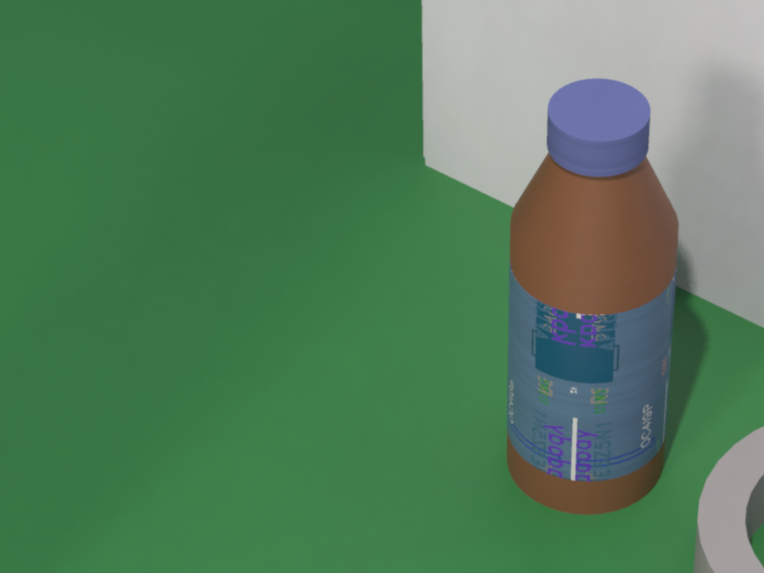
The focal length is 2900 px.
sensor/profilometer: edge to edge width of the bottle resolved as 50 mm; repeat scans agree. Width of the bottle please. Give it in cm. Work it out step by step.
Real span ≈ 5.0 cm (given)
So the width is 5.0 cm.
